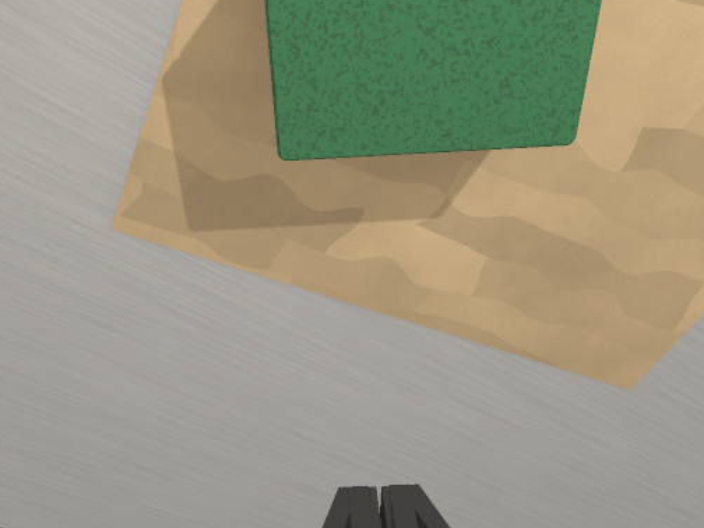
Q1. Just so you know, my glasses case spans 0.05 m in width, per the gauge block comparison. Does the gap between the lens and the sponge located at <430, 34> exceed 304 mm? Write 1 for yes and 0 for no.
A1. 0

